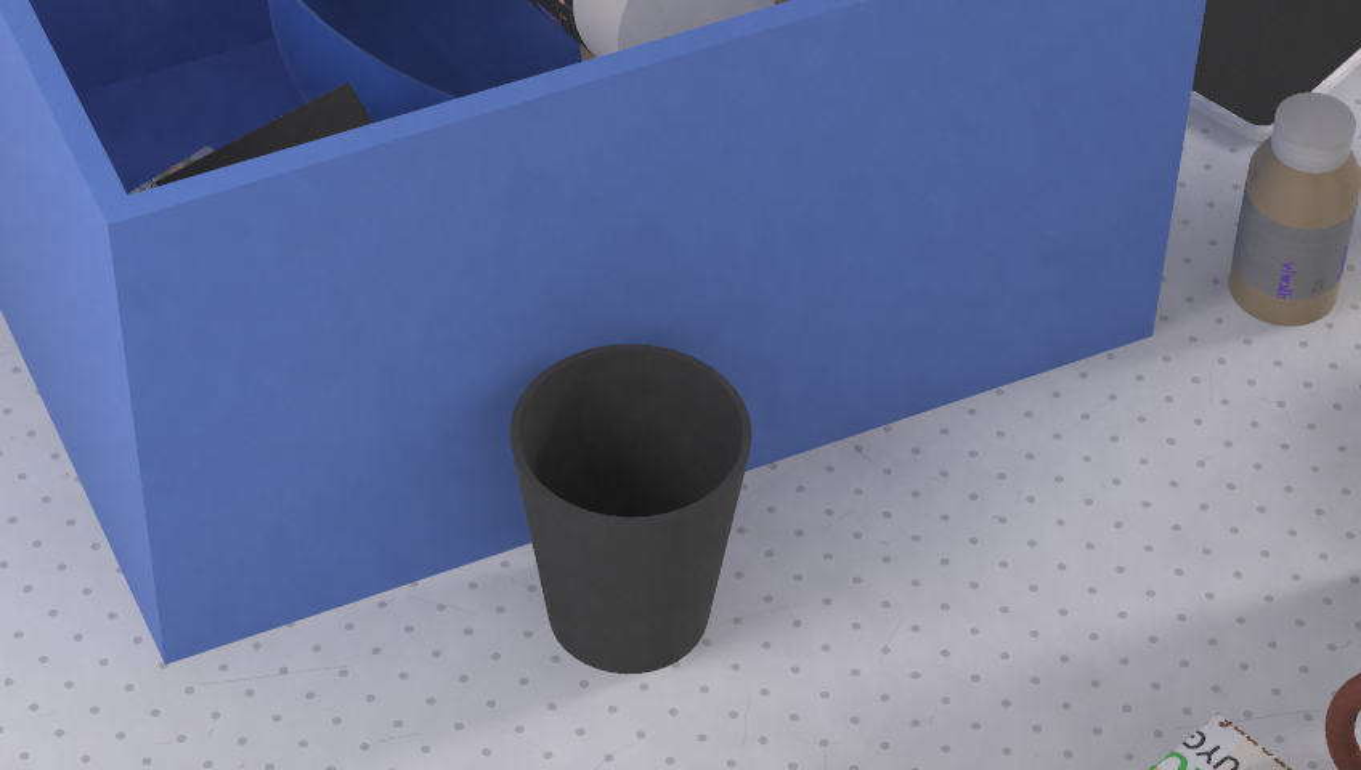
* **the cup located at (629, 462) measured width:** 8 centimetres.
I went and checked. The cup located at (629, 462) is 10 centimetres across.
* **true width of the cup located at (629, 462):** 10 centimetres.
